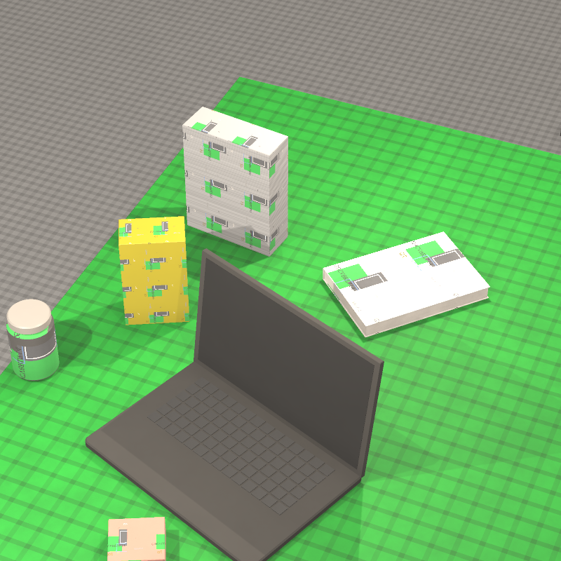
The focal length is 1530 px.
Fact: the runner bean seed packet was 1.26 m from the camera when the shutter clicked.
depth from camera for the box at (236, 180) 2.42 m
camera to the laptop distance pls 2.2 m
